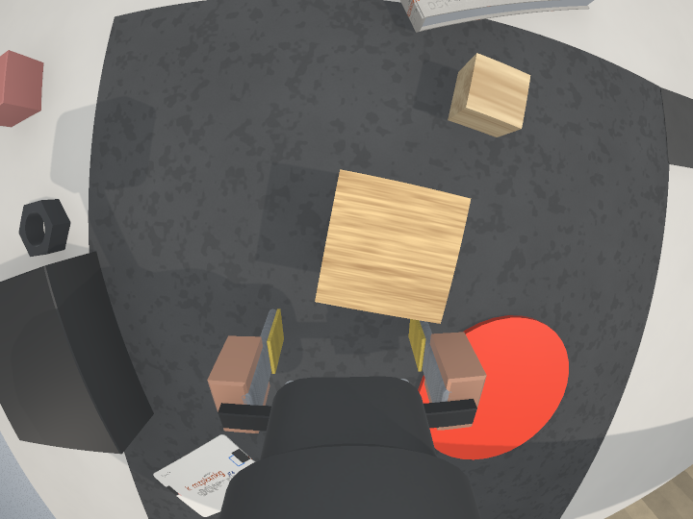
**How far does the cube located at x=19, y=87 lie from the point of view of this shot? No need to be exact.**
13 centimeters

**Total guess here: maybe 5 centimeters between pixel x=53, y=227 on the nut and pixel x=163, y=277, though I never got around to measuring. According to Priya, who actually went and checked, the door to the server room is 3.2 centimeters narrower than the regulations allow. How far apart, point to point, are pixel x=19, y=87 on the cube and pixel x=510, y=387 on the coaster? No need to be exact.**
35 centimeters

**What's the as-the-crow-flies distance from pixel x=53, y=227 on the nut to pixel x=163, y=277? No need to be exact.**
8 centimeters

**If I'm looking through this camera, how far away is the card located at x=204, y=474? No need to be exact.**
20 centimeters

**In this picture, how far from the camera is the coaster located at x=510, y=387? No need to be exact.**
18 centimeters

